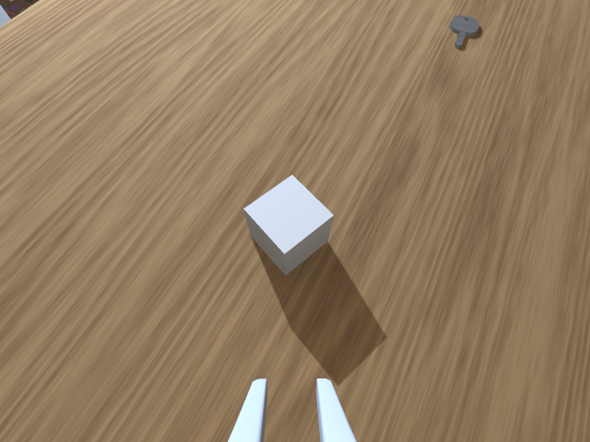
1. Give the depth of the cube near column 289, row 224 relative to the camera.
19.5 centimetres
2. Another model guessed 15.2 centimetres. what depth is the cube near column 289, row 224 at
19.5 centimetres
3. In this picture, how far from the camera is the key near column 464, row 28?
32.9 centimetres
